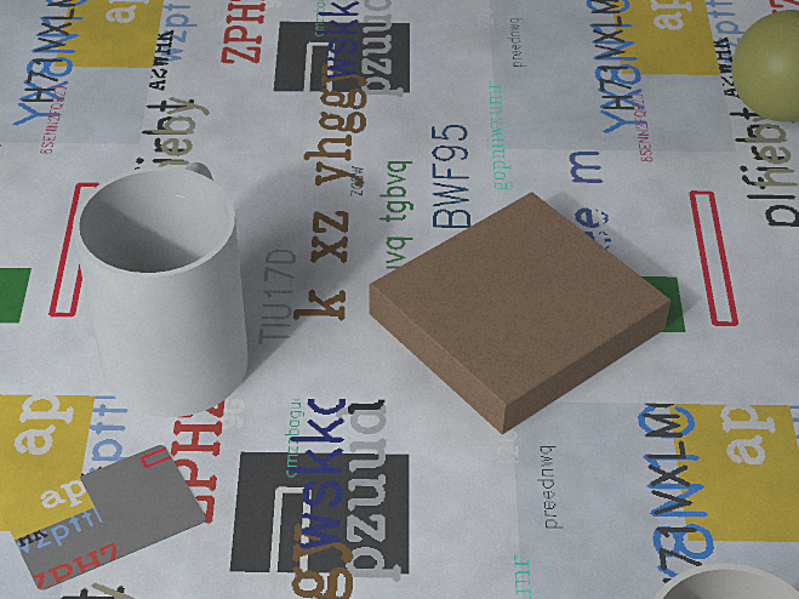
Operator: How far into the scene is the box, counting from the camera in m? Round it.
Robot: 0.78 m.
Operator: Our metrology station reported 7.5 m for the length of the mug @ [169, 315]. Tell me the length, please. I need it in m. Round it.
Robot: That 7.5 m doesn't fit this picture. I'd estimate 0.12 m.
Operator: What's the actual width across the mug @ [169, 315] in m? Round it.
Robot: 0.07 m.
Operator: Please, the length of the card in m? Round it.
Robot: 0.09 m.
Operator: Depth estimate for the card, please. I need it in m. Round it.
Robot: 0.72 m.
